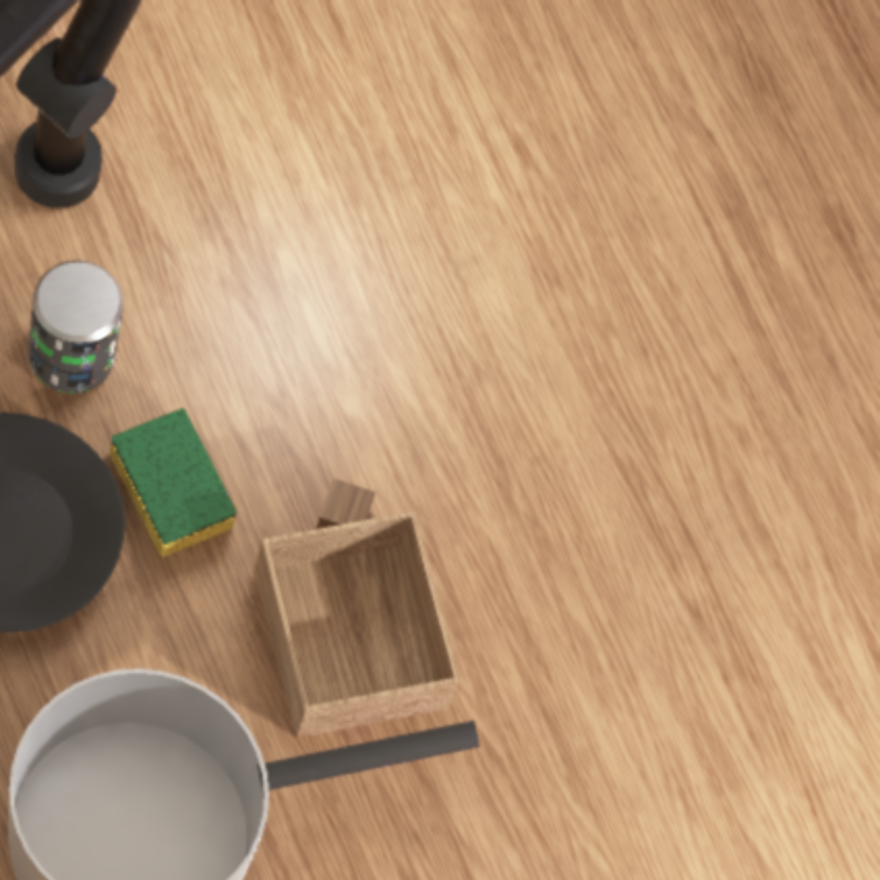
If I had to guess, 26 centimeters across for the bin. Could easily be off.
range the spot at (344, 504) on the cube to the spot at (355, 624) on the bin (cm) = 10
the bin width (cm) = 14
